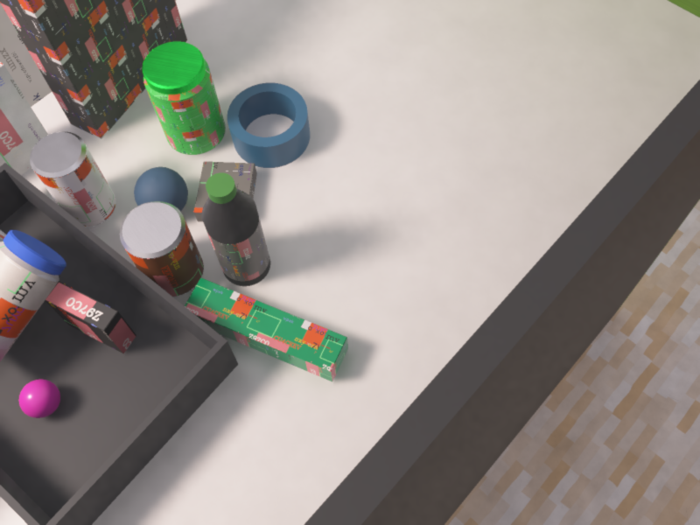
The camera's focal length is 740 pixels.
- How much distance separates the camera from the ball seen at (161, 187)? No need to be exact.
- 91 cm
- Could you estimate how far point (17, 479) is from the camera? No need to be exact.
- 81 cm
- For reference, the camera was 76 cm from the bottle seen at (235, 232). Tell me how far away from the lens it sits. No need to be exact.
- 76 cm
